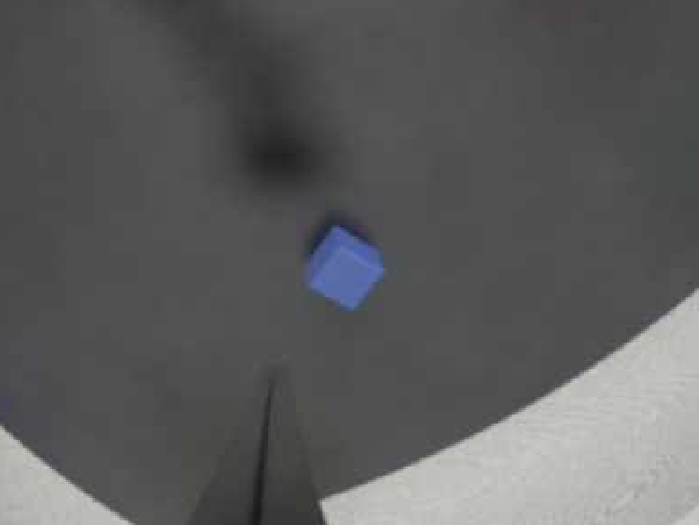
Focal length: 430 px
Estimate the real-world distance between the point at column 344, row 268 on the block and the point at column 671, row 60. 27.2 centimeters
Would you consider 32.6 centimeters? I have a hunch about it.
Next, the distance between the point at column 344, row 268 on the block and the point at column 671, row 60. 27.2 centimeters
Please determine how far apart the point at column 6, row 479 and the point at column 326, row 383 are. 202.8 centimeters
